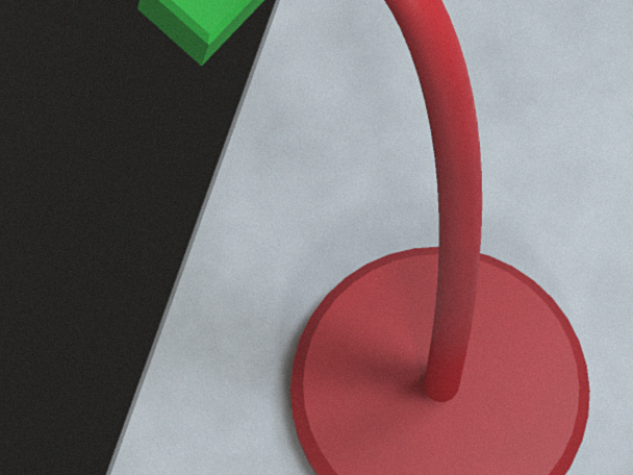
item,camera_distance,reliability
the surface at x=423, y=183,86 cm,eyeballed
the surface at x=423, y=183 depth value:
100.1 cm
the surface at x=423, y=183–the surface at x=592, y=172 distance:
7.2 cm
